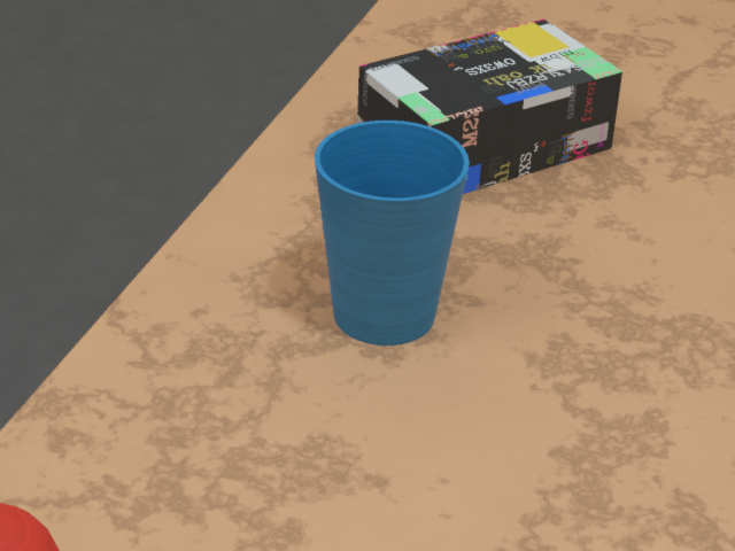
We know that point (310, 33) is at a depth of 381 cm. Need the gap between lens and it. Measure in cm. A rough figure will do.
381 cm
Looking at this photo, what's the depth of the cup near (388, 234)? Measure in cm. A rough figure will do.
roughly 115 cm
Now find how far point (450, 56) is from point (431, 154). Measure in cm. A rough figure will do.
roughly 25 cm
